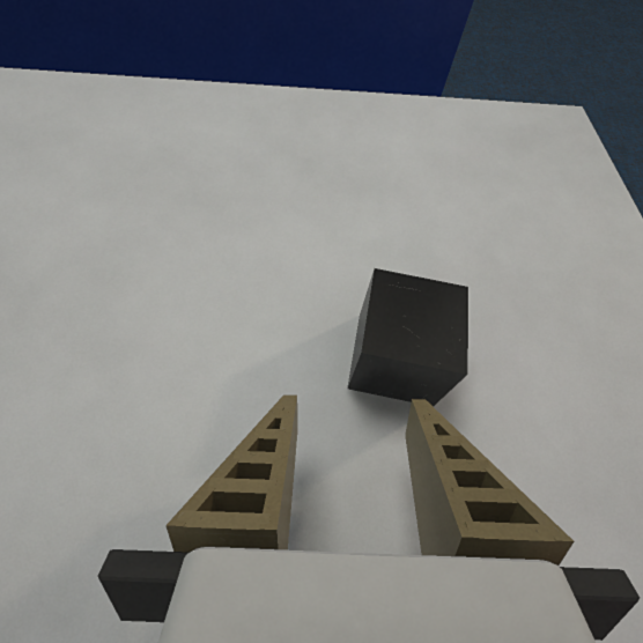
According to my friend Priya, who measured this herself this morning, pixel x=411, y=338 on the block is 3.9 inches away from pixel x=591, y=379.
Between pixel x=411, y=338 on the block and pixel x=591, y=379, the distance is 3.9 inches.
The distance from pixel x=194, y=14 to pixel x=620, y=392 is 23.8 inches.
